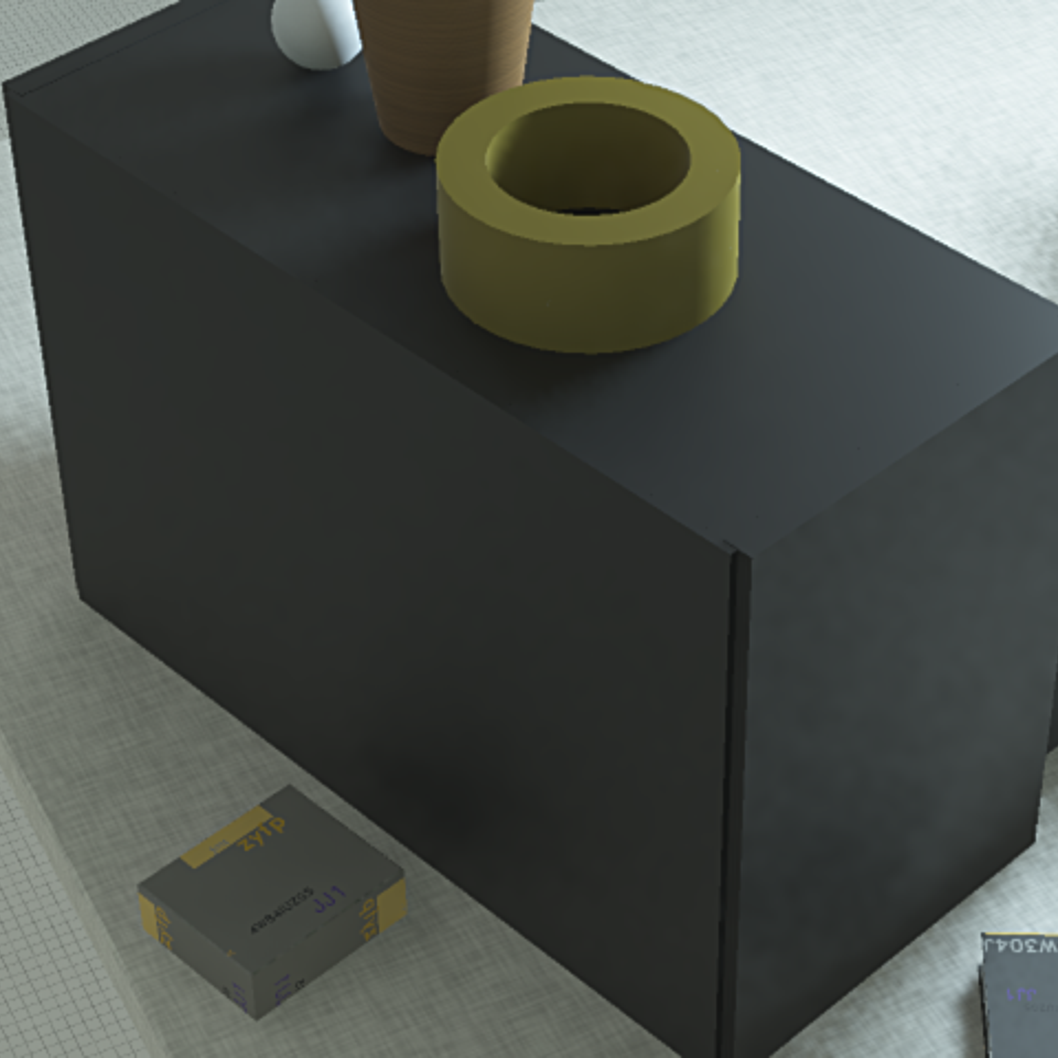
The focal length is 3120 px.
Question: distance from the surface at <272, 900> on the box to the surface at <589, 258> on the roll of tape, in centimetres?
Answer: Approximately 31.9 centimetres.

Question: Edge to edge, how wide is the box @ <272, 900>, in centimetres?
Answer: Just about 8.7 centimetres.

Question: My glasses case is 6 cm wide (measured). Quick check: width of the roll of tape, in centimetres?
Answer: 10.9 centimetres wide.

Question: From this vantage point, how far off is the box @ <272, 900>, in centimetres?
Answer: About 126.7 centimetres from the camera.

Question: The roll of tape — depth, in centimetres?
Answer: That's 111.5 centimetres.

